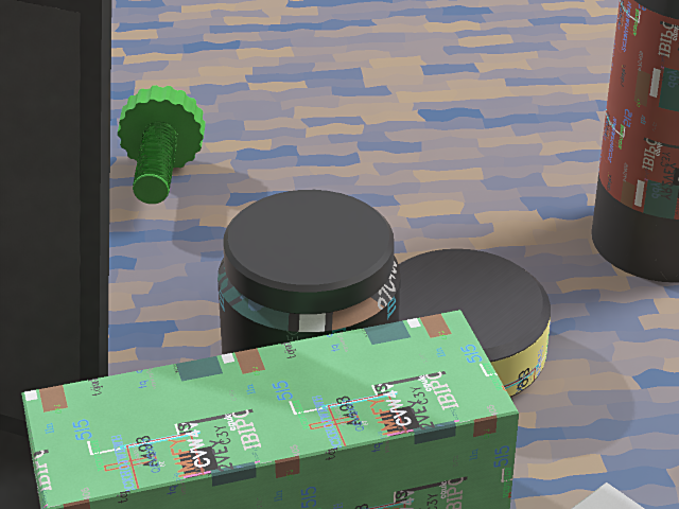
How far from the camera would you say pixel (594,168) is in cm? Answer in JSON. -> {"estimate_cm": 88.9}
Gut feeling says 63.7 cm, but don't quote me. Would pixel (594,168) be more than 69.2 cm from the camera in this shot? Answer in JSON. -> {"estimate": true}
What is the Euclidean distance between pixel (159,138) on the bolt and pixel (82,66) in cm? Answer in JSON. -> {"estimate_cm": 24.4}
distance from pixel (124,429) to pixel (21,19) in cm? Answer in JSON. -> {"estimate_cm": 16.7}
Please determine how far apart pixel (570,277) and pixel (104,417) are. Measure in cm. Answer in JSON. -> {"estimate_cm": 31.5}
